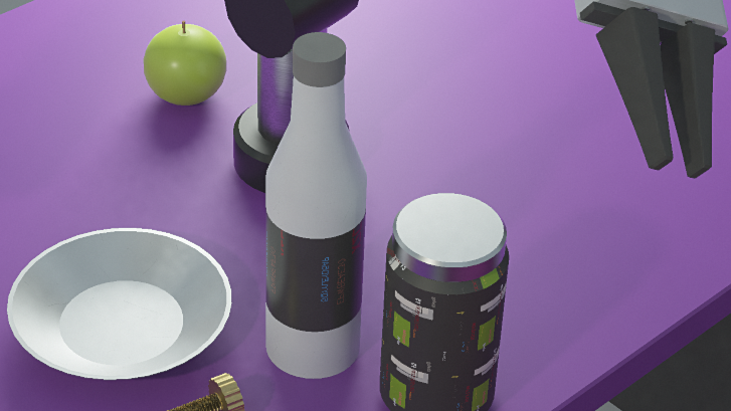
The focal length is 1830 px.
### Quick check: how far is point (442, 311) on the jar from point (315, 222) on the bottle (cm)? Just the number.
9.1

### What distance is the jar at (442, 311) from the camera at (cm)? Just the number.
104.9

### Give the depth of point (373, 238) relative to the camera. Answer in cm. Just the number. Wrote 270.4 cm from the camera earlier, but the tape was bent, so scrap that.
125.5

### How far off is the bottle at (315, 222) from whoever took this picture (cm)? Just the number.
106.8

